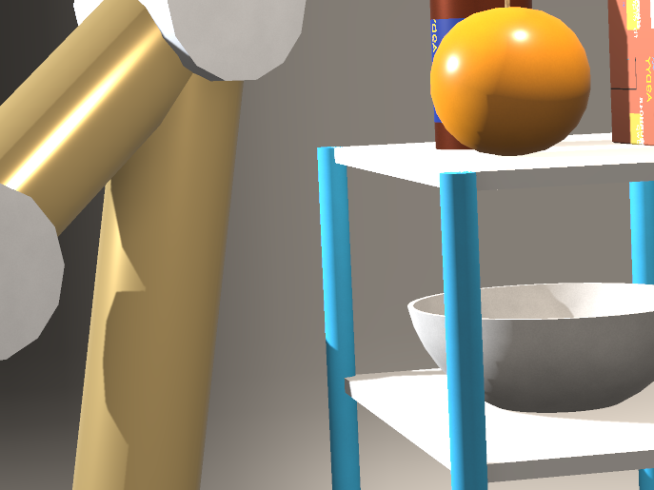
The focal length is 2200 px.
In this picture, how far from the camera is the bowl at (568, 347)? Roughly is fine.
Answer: about 110 cm
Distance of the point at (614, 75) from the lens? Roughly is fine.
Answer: about 120 cm
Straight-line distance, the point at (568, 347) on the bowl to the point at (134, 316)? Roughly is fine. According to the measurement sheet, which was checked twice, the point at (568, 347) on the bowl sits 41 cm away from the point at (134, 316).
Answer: 41 cm
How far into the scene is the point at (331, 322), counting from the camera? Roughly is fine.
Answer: about 128 cm
